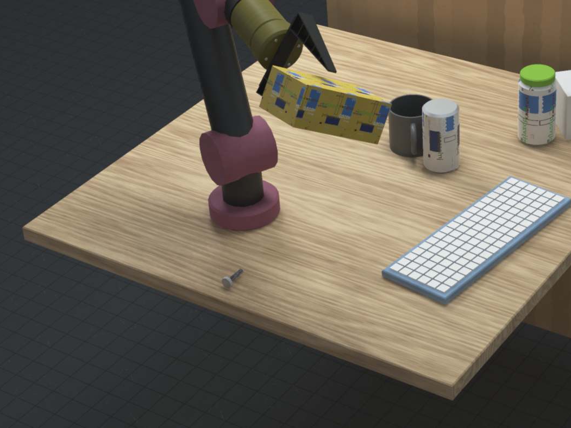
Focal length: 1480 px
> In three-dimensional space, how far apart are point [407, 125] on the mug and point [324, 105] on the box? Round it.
Roughly 2 feet.
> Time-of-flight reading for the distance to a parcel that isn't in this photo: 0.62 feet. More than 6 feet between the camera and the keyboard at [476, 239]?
Yes
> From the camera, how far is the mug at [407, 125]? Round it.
9 feet.
